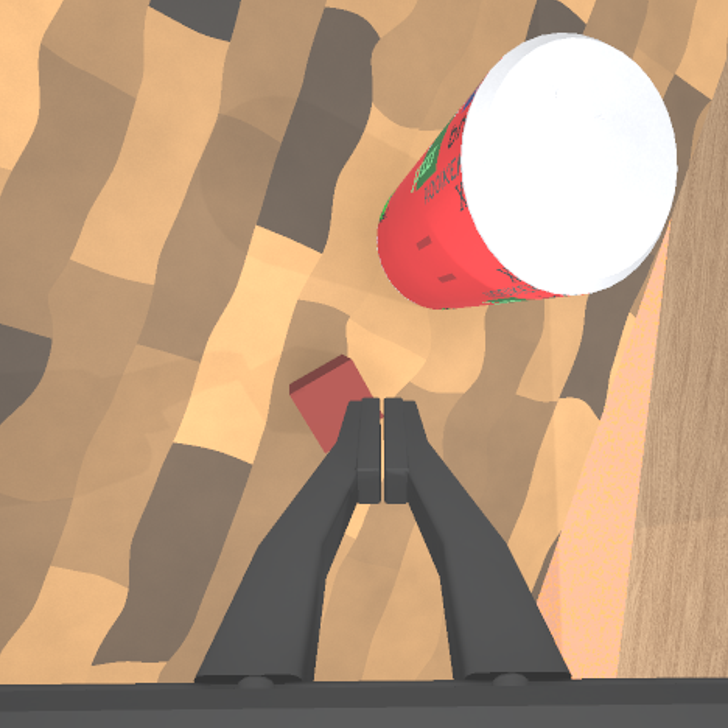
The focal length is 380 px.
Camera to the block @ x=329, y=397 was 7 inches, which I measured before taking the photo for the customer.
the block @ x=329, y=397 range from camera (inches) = 7
